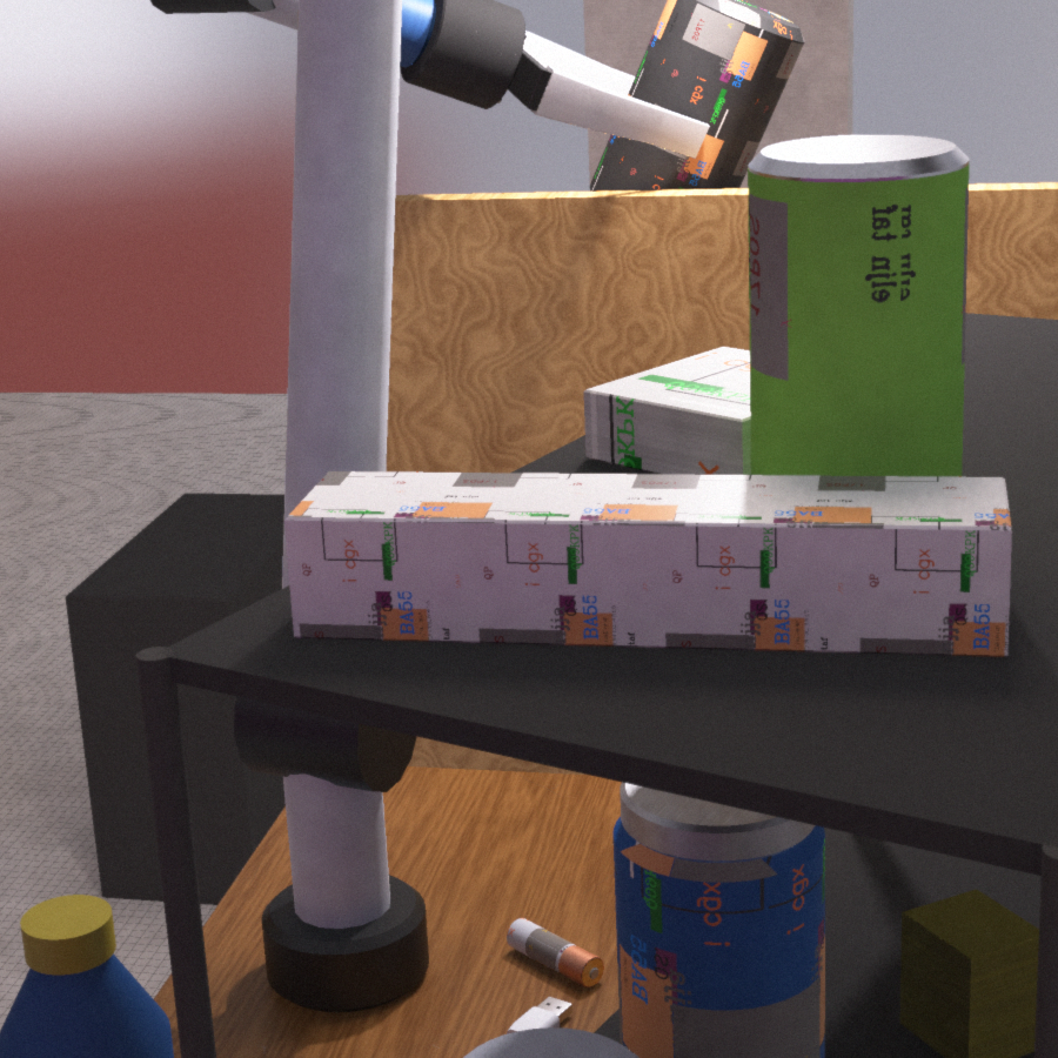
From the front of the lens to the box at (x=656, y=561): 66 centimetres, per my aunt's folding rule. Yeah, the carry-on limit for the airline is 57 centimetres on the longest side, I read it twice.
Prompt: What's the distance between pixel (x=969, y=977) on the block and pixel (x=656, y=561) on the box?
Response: The segment joining pixel (x=969, y=977) on the block and pixel (x=656, y=561) on the box has a length of 38 centimetres.

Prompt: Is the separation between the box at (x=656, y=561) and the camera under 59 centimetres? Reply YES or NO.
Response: NO.

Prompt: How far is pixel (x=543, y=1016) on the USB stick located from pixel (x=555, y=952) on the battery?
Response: Straight-line distance, pixel (x=543, y=1016) on the USB stick to pixel (x=555, y=952) on the battery: 5 centimetres.

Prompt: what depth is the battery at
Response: The range from the camera to the battery is 107 centimetres.

